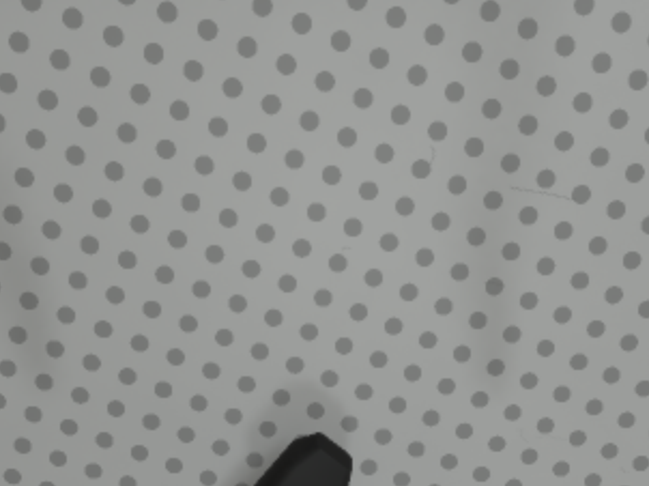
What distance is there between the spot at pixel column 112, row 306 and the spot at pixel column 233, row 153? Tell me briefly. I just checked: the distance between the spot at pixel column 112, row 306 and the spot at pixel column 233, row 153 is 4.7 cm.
4.7 cm, as you mentioned.
